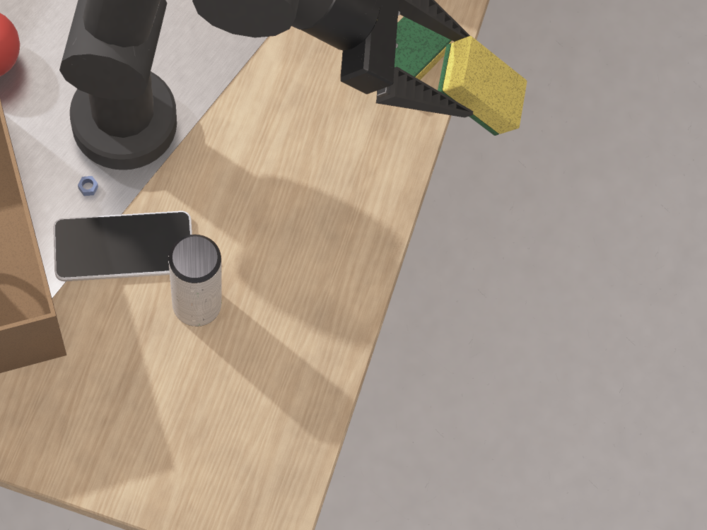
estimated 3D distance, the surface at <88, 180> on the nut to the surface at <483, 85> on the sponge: 1.5 feet
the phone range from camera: 5.7 feet
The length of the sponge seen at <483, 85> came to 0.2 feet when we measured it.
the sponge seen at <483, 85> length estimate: 0.2 feet
